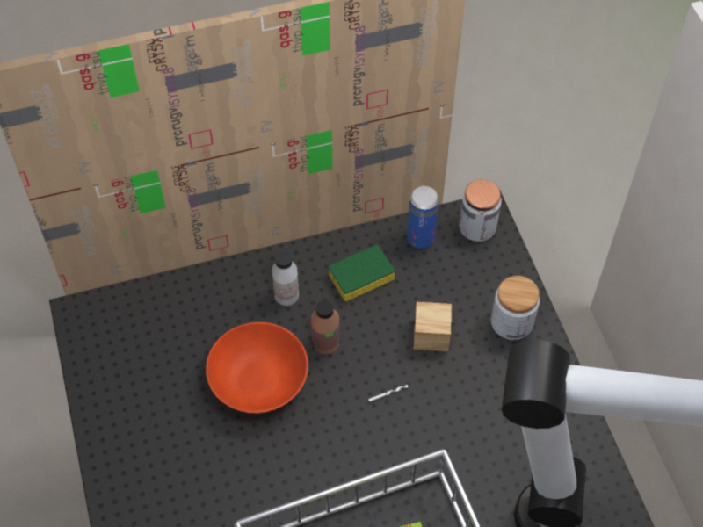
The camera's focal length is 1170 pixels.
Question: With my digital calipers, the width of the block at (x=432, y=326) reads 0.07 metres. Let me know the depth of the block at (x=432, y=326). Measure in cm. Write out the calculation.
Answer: Physical size ~ 7.0 cm (given)
Endpoints: (415, 325), (450, 327)
Apparent size = sqrt((450 - 415)**2 + (327 - 325)**2) = 35 px
Depth = focal length * physical size / apparent size = 1170 * 7.0 / 35 = 234.0 cm
